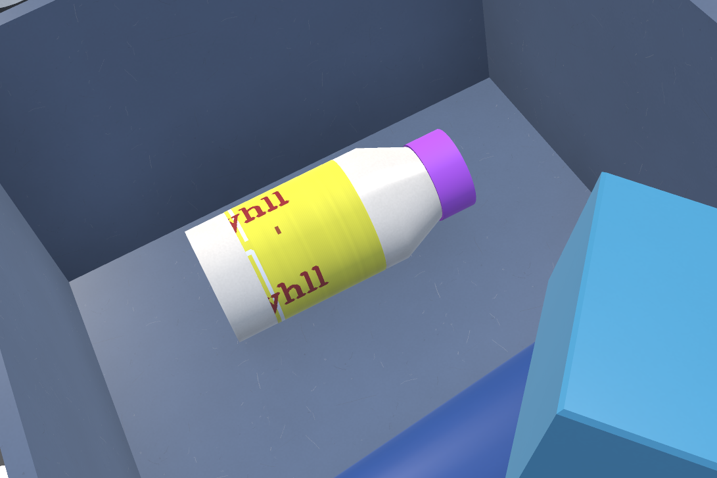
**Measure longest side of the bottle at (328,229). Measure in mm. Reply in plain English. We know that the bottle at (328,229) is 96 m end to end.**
I think there's been a mix-up: it looks like 96mm, not 96 m.

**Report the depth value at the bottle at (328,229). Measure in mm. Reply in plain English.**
Around 336mm.

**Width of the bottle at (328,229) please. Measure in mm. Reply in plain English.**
My estimate is 42mm.

